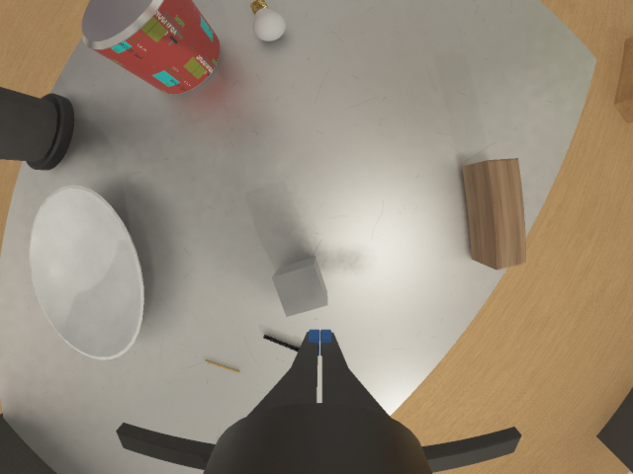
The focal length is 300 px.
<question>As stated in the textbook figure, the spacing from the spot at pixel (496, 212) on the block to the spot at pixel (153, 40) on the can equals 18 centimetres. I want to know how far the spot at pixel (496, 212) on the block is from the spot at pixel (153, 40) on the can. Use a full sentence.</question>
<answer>Measured point to point, the spot at pixel (496, 212) on the block and the spot at pixel (153, 40) on the can are 18 centimetres apart.</answer>
